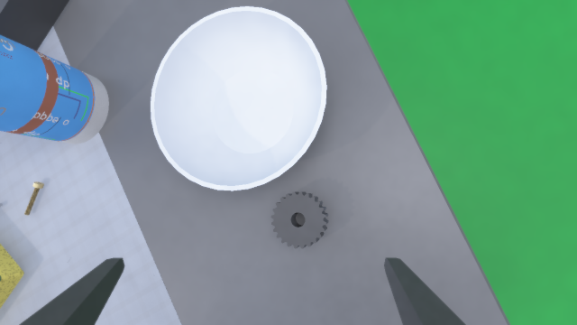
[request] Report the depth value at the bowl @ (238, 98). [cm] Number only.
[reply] 24.4
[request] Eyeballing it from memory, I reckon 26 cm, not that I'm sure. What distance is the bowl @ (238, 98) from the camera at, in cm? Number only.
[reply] 24.4
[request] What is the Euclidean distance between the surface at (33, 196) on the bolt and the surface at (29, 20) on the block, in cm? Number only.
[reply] 16
